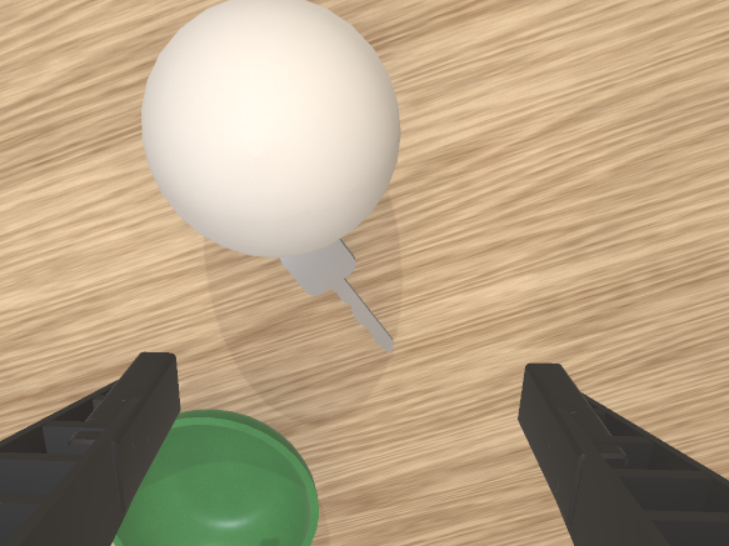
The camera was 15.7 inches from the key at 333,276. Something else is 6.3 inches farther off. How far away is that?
Going by the figure you gave, it's 22 inches.
